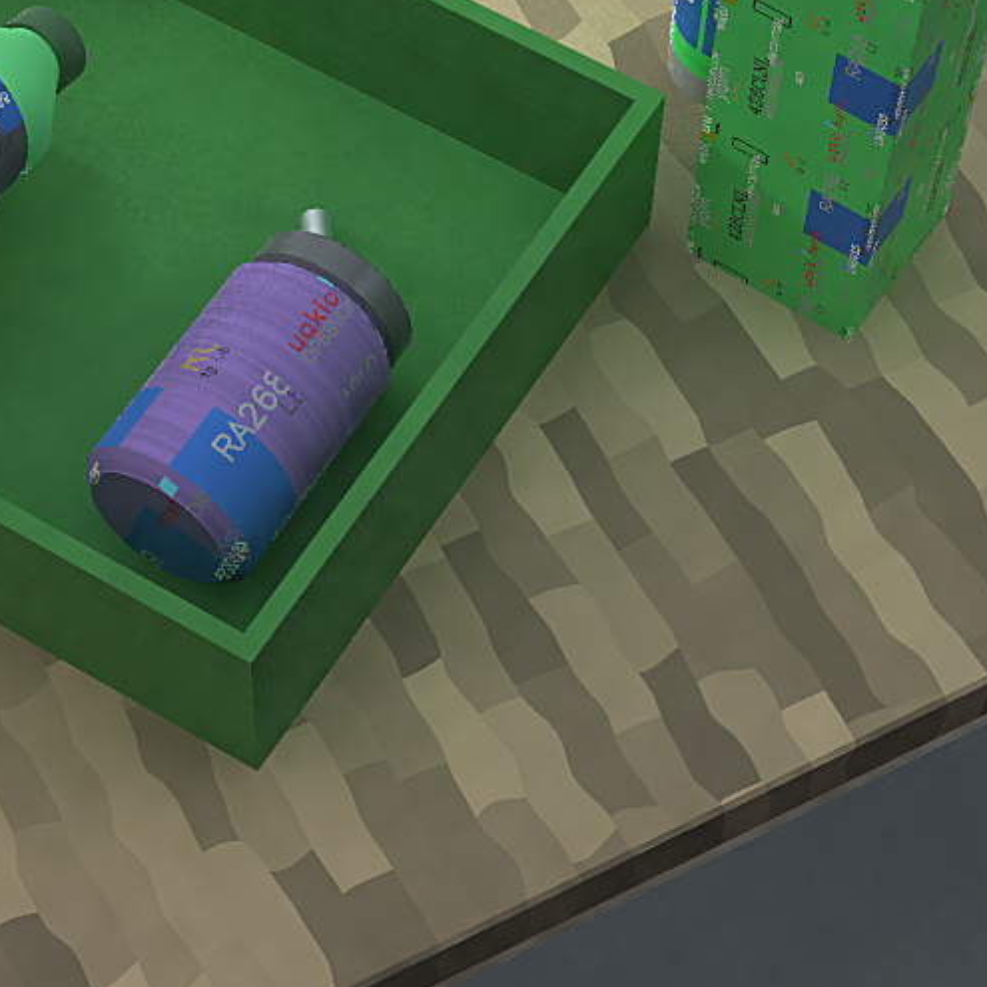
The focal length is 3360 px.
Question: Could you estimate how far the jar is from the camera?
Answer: 1.092m

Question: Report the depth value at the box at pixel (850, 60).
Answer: 1.071m

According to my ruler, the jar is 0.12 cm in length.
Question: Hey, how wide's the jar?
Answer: 0.063m

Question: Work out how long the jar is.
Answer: It looks closer to 0.124m, so I'd double-check that 0.12 cm.

